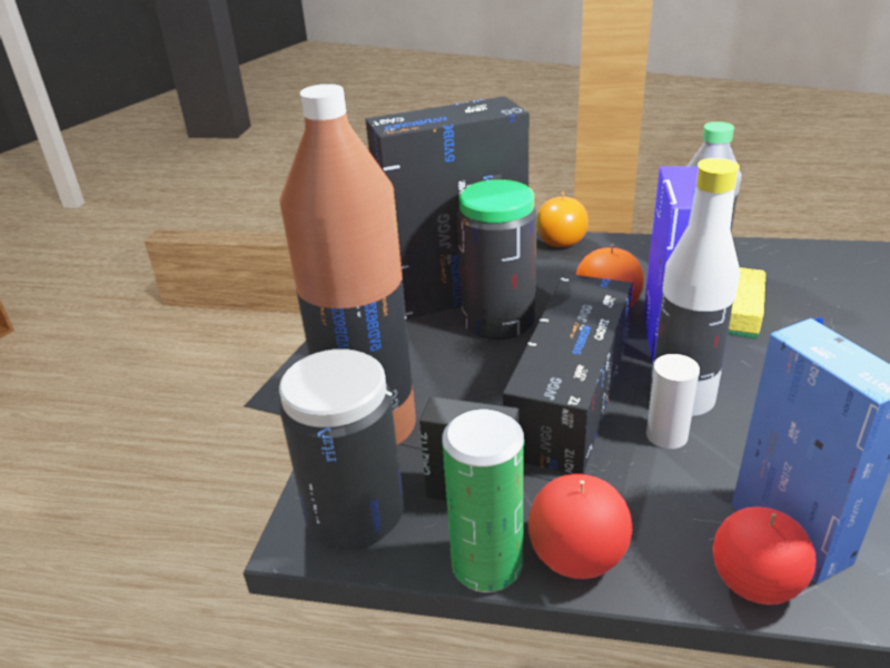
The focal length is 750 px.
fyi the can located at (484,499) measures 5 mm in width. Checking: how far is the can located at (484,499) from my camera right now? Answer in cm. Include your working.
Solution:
5 mm can't be right, so I'll go by the picture.
Real span ≈ 5.0 cm
Opposite edges: (447, 501), (522, 501)
Span in the image = 522 − 447 = 75 px
Distance = focal length × real span ÷ span in the image = 750 × 5.0 ÷ 75 = 50.0 cm
